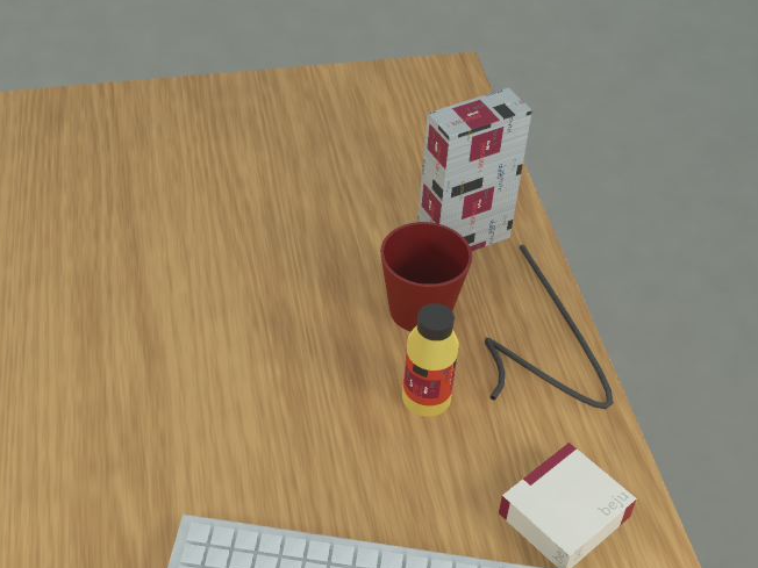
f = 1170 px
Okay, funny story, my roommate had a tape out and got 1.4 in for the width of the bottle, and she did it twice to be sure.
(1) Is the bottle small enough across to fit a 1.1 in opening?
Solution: No
